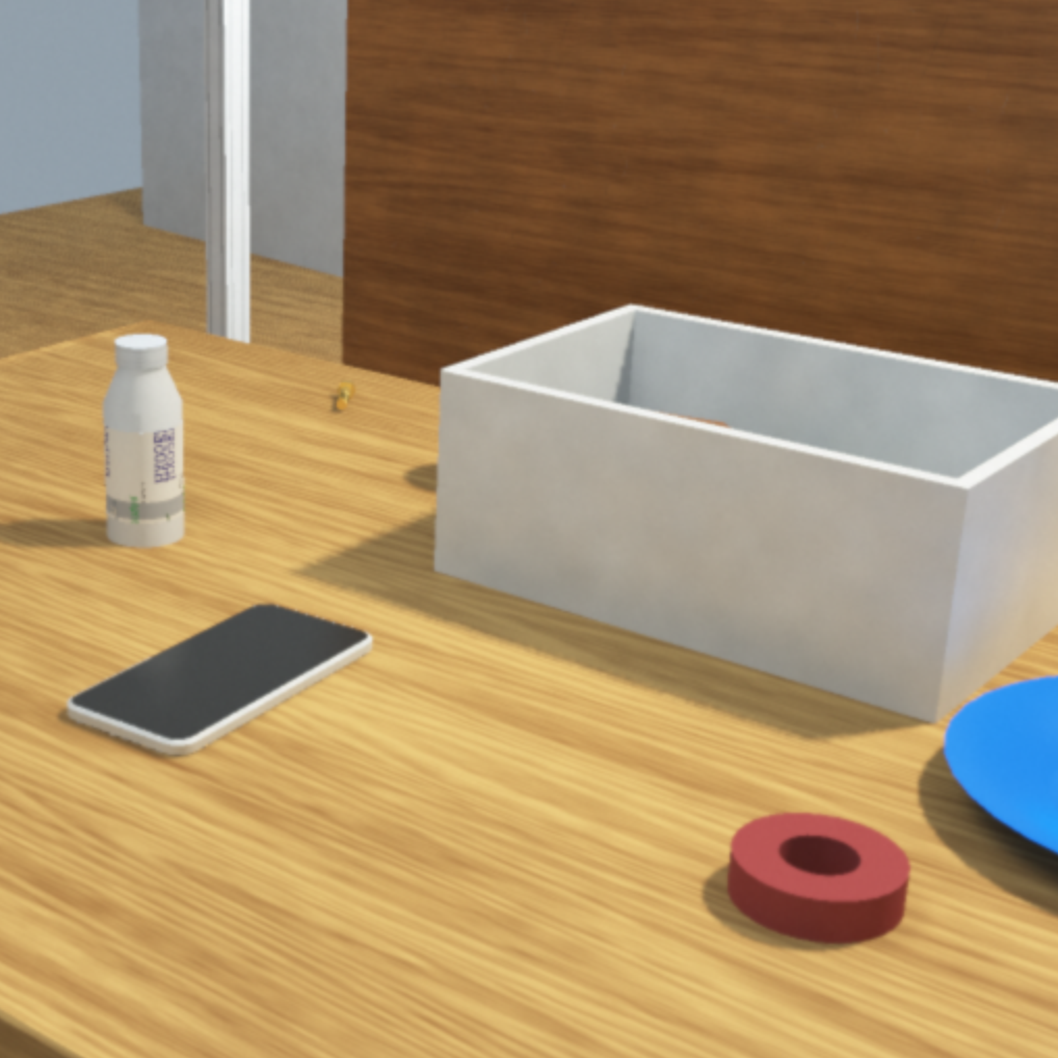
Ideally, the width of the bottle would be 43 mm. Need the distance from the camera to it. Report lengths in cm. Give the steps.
Real span ~ 4.5 cm
Edge pixels: (104, 441), (181, 439)
Span in the image = sqrt((181 - 104)**2 + (441 - 439)**2) = 77 px
Focal length ~ 1900 px
Distance = focal length * real span / span in the image = 1900 * 4.5 / 77 = 111.0 cm
